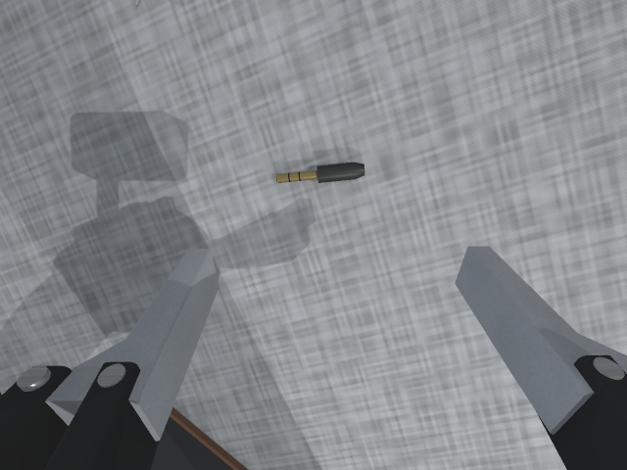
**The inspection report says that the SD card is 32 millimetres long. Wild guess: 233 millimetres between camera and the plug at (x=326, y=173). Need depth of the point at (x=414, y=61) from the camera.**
188 millimetres, roughly.

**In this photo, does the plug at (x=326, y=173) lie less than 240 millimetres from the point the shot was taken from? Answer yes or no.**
yes

